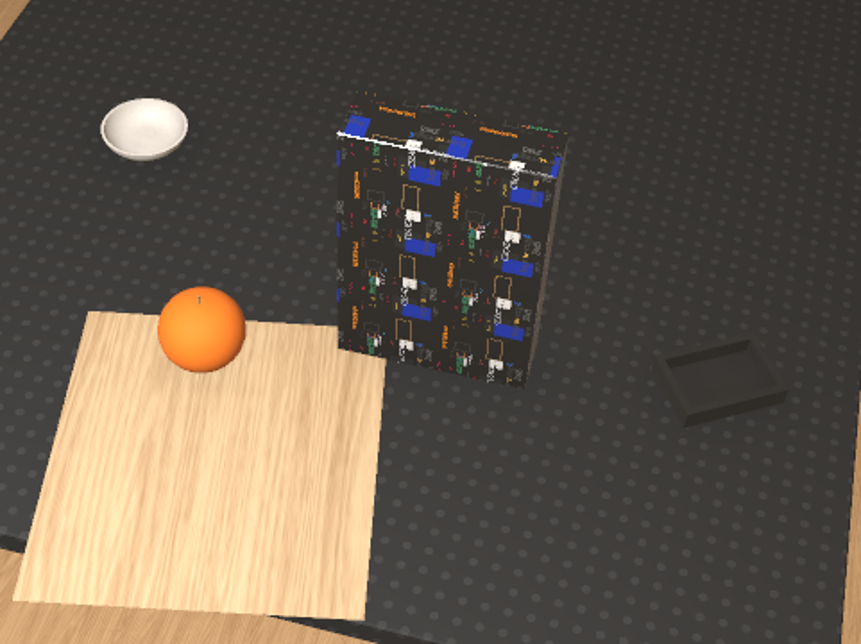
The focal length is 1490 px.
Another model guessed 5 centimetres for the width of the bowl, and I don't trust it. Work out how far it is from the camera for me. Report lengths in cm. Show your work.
Actual size ~ 8.9 cm
Edge pixels: (101, 129), (187, 129)
Apparent size = 187 - 101 = 86 px
Distance from the camera = focal length * actual size / apparent size = 1490 * 8.9 / 86 = 154.2 cm
